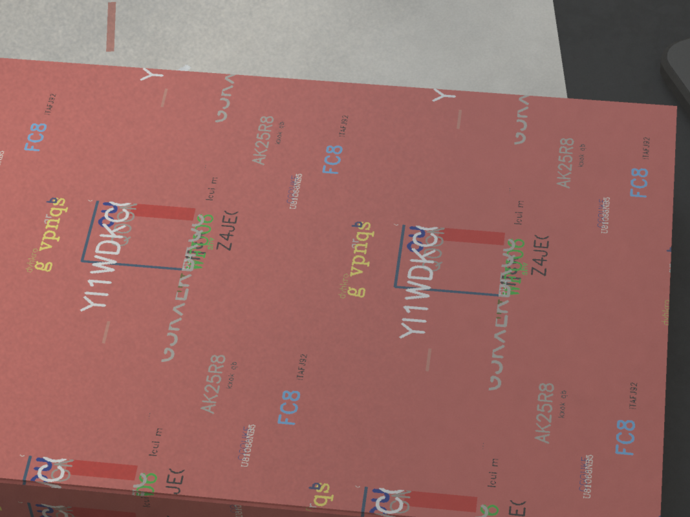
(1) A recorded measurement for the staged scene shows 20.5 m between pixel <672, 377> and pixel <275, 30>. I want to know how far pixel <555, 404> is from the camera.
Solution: 62.8cm
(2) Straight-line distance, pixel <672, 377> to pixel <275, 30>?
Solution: I think there's been a mix-up: it looks like 20.5cm, not 20.5 m.
